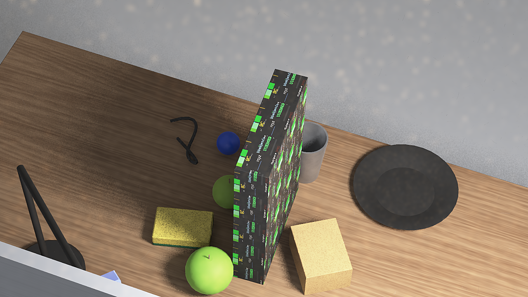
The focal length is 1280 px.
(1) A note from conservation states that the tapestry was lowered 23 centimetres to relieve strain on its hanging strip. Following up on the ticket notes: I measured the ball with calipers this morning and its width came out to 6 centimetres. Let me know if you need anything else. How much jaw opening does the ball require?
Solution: Edge to edge, the ball spans 6 centimetres.
